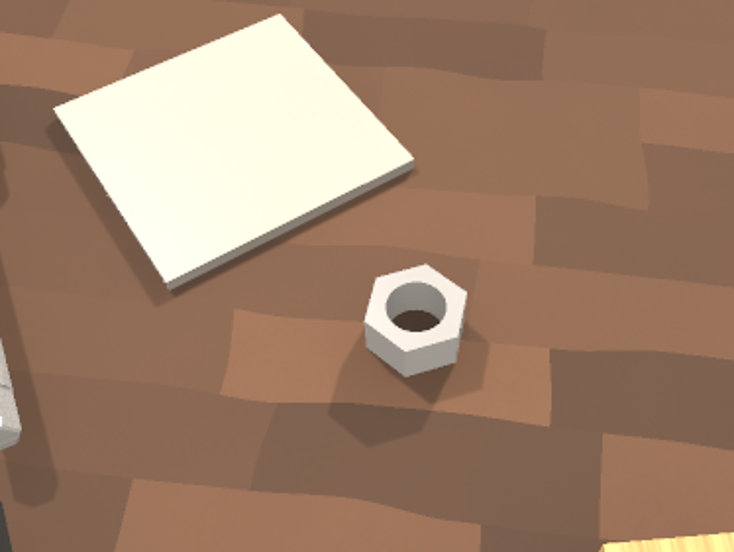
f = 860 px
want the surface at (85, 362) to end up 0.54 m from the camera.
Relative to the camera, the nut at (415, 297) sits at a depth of 0.184 m.
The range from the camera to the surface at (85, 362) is 0.183 m.
